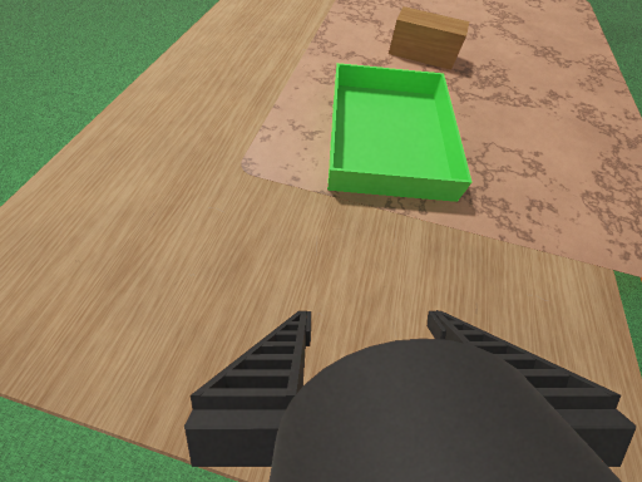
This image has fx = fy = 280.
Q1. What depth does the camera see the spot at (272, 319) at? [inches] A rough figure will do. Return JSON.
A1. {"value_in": 8}

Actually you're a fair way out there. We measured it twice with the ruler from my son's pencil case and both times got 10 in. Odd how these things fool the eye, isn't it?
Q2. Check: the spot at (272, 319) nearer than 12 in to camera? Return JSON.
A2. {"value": true}

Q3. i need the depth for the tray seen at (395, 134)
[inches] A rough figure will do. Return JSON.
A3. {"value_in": 15}

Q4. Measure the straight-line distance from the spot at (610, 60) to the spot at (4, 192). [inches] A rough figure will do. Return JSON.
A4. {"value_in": 107}

